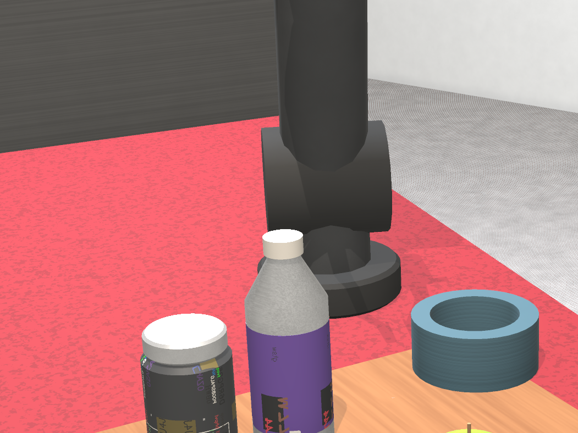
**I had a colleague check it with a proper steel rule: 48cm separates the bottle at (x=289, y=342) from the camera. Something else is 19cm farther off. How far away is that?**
67cm

